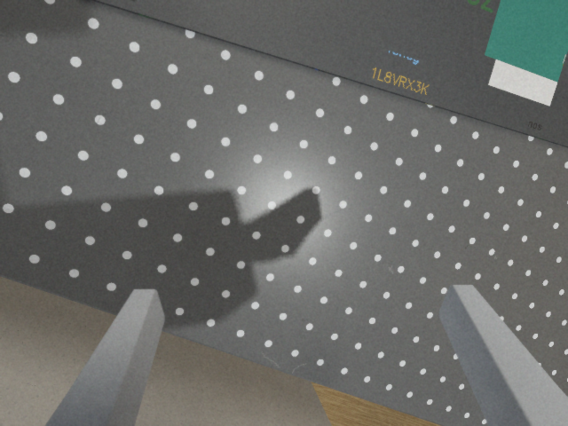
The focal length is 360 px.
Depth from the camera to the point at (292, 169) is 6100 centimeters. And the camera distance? That 6100 centimeters doesn't fit this picture. I'd estimate 19.5 centimeters.
